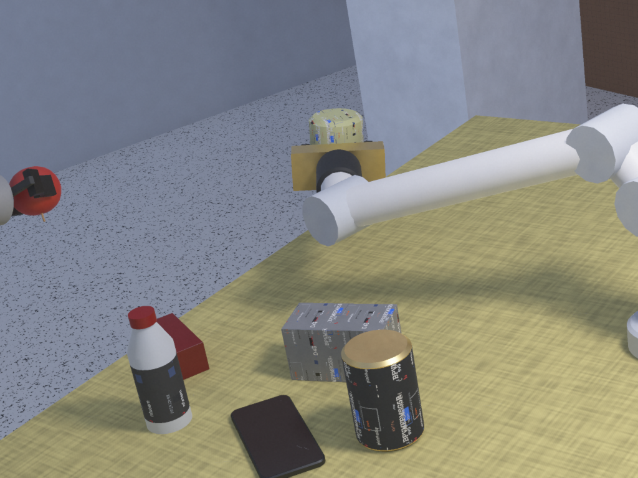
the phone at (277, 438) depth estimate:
126 centimeters.
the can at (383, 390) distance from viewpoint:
118 centimeters.
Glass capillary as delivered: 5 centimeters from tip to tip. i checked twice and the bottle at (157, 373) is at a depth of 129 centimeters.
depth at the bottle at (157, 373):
129 centimeters.
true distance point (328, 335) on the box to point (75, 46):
343 centimeters.
